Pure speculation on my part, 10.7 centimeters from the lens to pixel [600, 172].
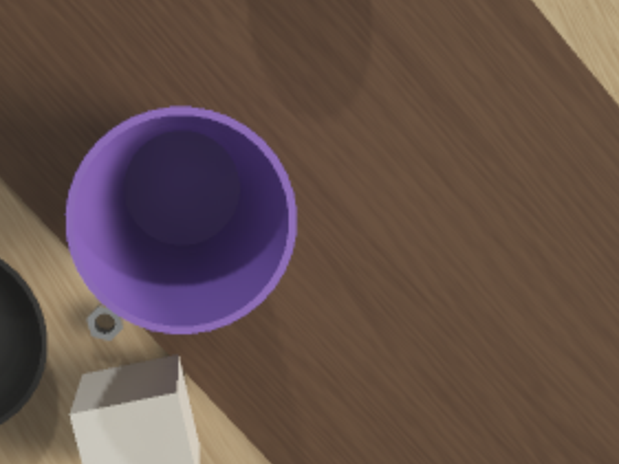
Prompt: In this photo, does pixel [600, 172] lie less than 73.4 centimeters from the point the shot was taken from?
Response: Yes.

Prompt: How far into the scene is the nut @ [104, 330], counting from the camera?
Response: Approx. 44.9 centimeters.

